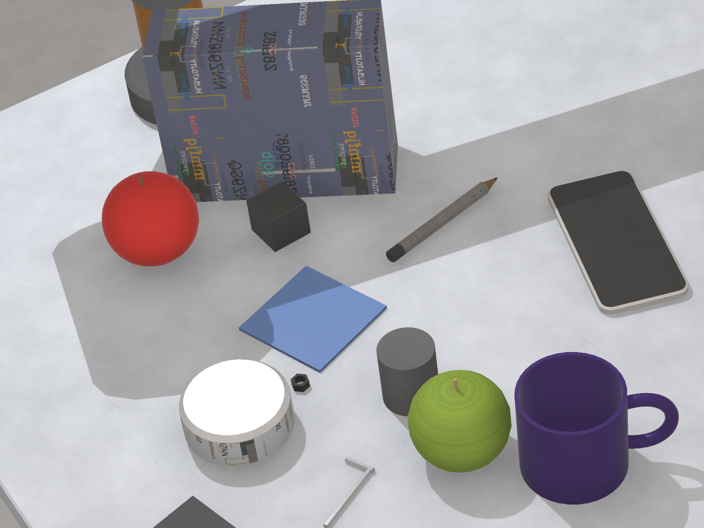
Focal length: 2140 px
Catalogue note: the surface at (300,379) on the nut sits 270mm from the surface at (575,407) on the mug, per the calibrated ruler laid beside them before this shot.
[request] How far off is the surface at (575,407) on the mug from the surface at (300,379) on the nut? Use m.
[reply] 0.27
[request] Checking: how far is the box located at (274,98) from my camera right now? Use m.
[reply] 2.15
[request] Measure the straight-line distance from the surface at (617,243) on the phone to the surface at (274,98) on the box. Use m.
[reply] 0.37
